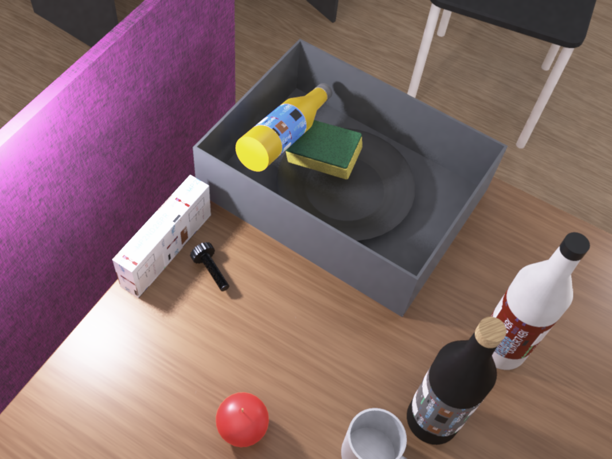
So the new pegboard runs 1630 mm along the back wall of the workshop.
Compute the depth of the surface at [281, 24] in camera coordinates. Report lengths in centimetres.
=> Close to 264.1 centimetres.
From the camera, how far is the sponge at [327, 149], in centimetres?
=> 123.3 centimetres.
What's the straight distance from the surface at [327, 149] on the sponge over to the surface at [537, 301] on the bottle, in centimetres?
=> 43.9 centimetres
